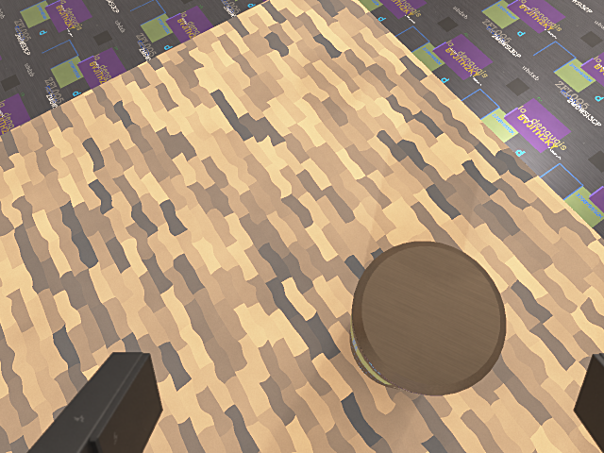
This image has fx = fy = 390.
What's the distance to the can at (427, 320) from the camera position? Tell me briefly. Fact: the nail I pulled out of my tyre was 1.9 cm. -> The camera is 15.8 cm from the can at (427, 320).
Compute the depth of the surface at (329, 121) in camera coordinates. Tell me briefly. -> Looks like 34.6 cm.
